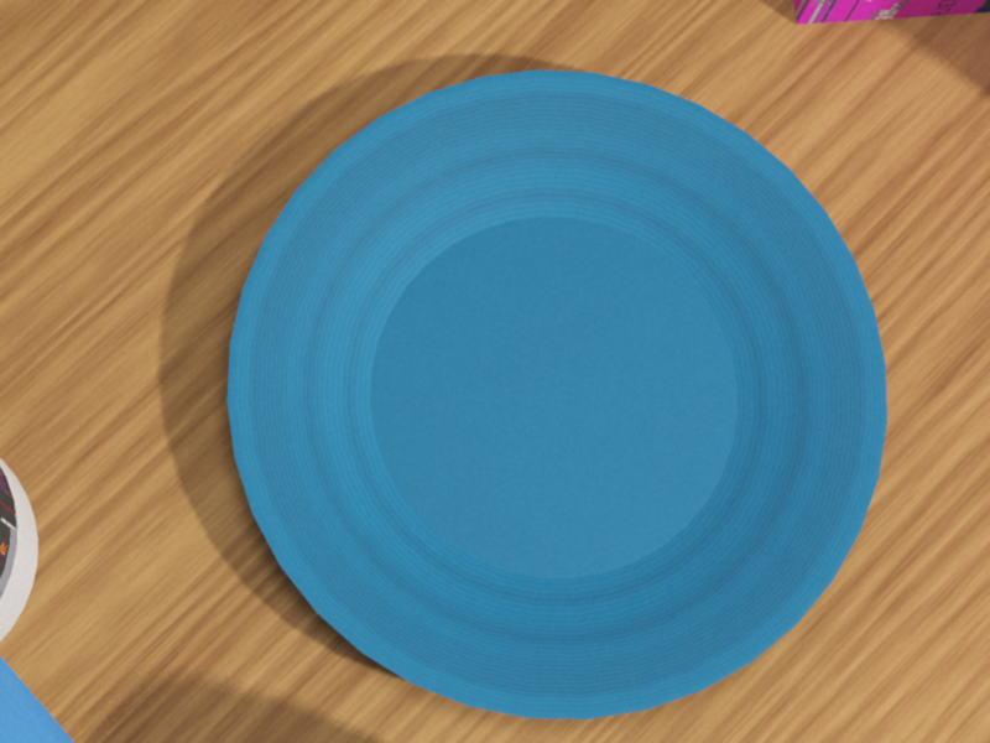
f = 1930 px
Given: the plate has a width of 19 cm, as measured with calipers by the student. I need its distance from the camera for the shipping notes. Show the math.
True span = 19.0 cm (as stated)
Edges: (228, 394), (886, 394)
Span in the image = 886 - 228 = 658 px
Depth = focal length · true span / span in the image = 1930 · 19.0 / 658 = 55.7 cm
